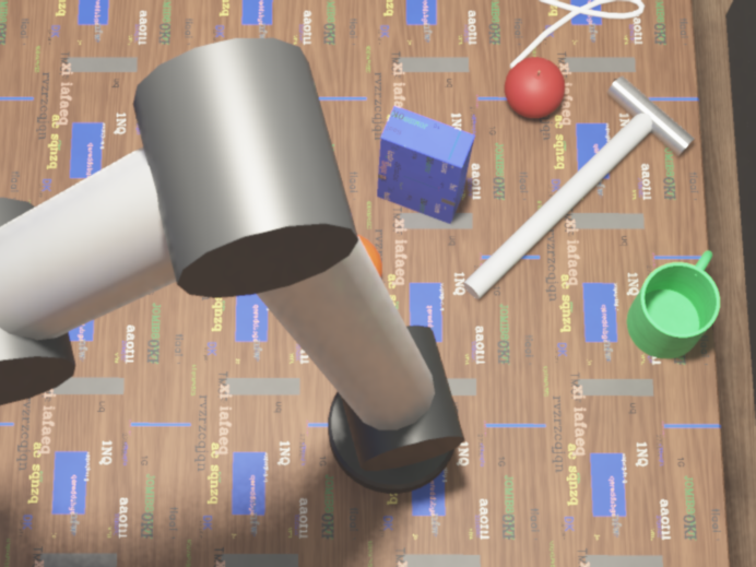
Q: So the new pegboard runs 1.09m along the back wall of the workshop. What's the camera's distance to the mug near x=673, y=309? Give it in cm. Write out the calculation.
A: Actual size ≈ 11.3 cm
Opposite edges: (641, 348), (705, 268)
Size in the image = √((705 − 641)² + (348 − 268)²) = 102 px
Focal length ≈ 1590 px
Distance from the camera = focal length × actual size ÷ size in the image = 1590 × 11.3 ÷ 102 = 176.1 cm
